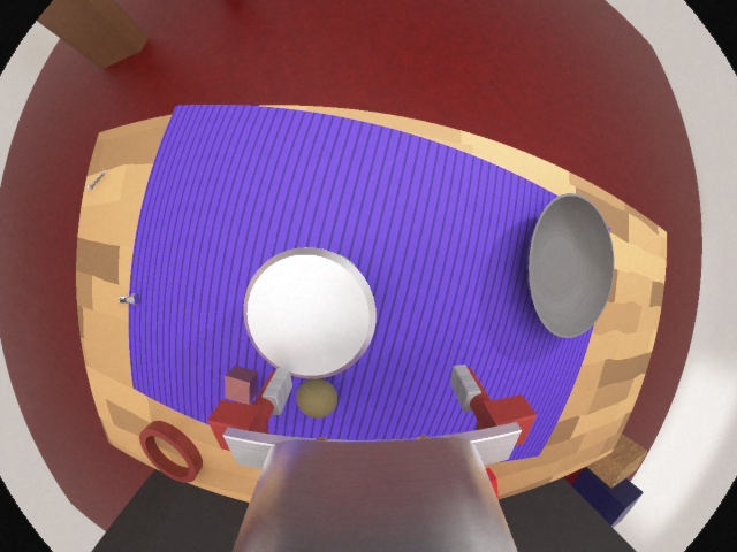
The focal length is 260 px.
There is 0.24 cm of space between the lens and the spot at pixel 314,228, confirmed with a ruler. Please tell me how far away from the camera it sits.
I think there's been a mix-up: it looks like 0.236 m, not 0.24 cm.
